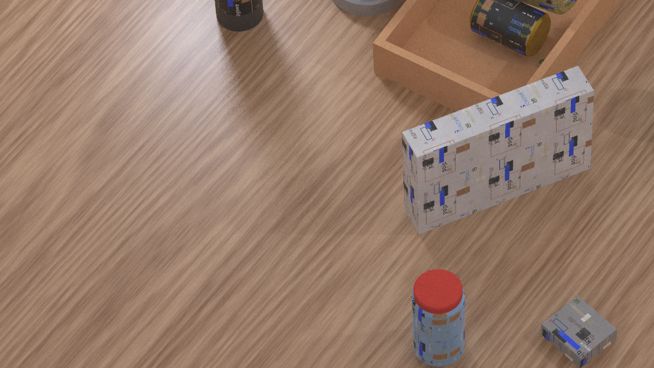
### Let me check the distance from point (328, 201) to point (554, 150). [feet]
1 foot

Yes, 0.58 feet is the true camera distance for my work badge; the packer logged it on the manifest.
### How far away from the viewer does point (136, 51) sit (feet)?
16 feet

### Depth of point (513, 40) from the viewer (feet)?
16 feet

